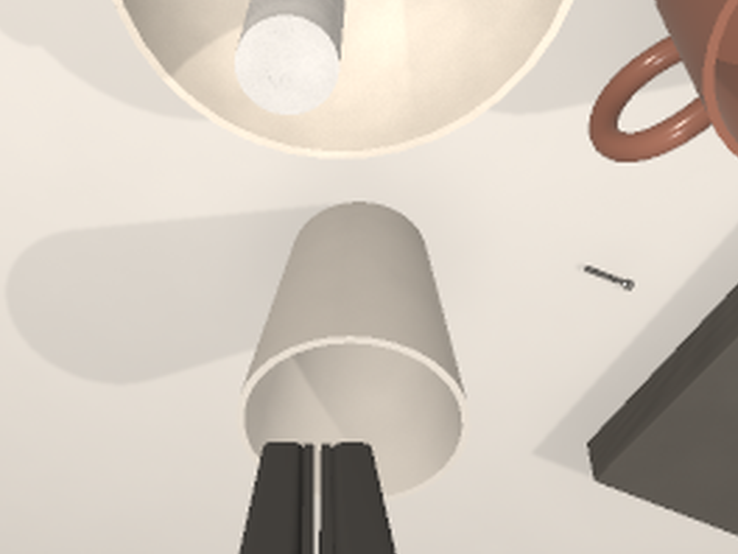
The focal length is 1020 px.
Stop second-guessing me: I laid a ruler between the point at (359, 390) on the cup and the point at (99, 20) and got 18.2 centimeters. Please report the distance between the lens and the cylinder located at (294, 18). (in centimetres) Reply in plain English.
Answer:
The scene depth at the cylinder located at (294, 18) is 29.6 centimeters.
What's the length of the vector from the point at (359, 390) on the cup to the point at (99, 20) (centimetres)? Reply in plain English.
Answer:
The vector from the point at (359, 390) on the cup to the point at (99, 20) has a length of 18.2 centimeters.
